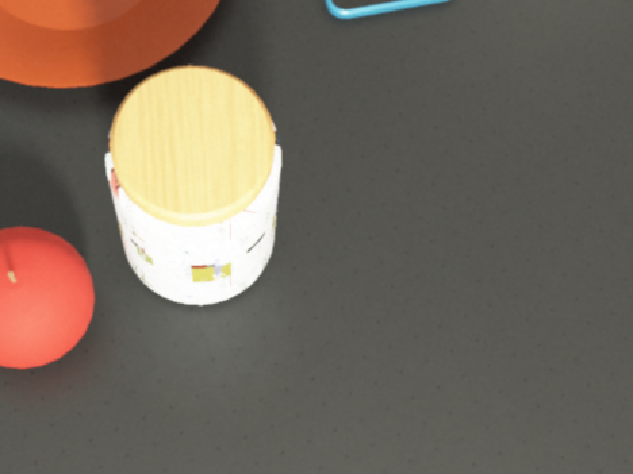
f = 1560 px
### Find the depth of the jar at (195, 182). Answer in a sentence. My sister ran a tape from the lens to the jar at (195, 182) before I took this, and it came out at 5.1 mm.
That 5.1 mm doesn't fit this picture. I'd estimate 667 mm.

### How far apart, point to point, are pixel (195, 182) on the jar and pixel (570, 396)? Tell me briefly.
243 mm

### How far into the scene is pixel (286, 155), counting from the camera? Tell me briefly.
Estimated at 821 mm.

